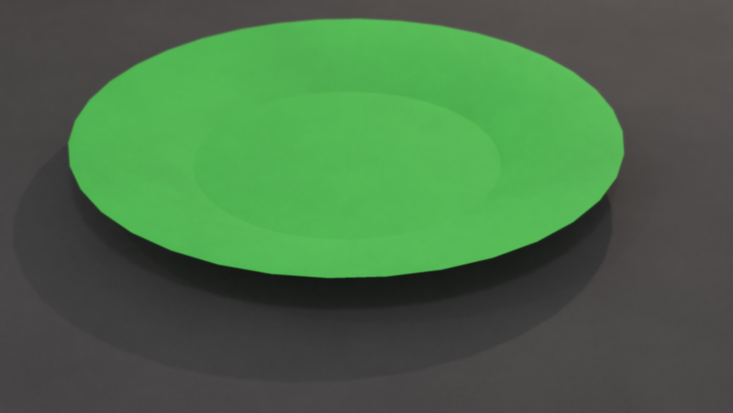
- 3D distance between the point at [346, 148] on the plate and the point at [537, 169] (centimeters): 6.8
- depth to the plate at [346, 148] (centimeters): 46.8
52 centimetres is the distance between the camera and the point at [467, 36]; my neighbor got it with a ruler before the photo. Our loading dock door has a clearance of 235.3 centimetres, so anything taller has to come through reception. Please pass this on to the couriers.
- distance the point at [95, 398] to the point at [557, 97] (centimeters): 20.6
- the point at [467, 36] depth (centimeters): 52
